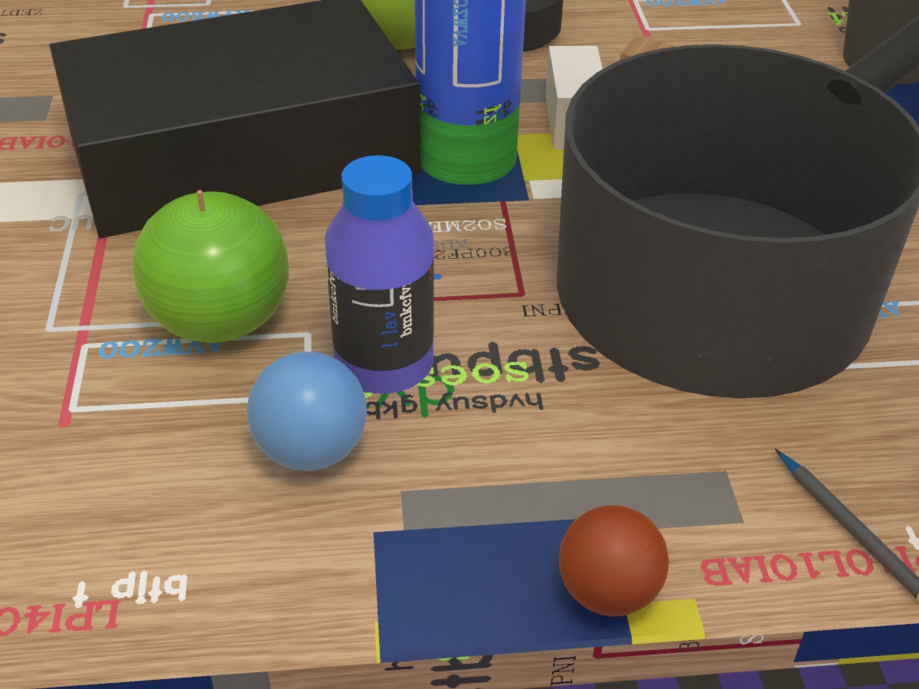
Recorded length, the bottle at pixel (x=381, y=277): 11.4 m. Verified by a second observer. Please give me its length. That 11.4 m doesn't fit this picture. I'd estimate 11.4 cm.
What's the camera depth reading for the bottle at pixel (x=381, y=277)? 51.8 cm
